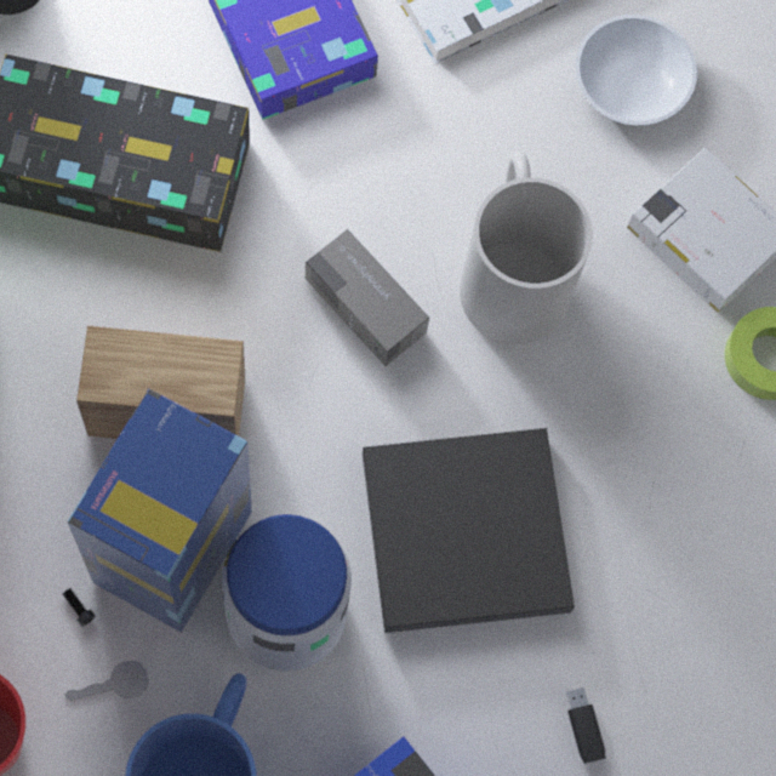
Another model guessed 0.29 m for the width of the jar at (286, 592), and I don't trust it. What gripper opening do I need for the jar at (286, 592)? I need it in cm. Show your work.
Distance ~ 122.7 cm
Edges: (223, 592), (349, 592)
Span in the image = 349 - 223 = 126 px
Focal length ~ 2010 px
True span = distance * span in the image / focal length = 122.7 * 126 / 2010 = 7.7 cm
